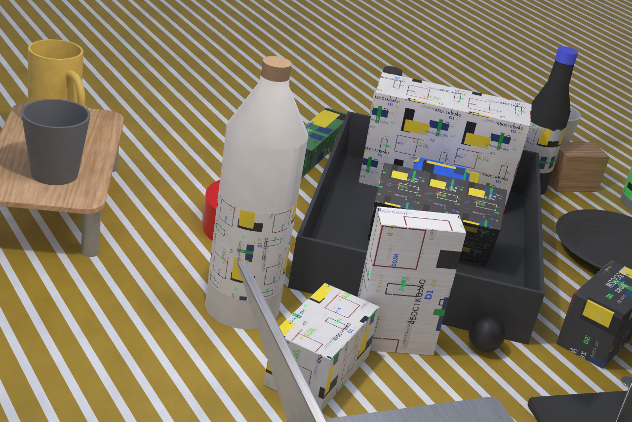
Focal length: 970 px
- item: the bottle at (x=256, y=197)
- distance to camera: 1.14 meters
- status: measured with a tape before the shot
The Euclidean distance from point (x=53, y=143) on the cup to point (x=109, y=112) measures 0.27 meters.
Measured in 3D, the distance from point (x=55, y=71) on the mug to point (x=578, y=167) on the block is 0.9 meters.
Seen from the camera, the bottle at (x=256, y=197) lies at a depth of 1.14 meters.
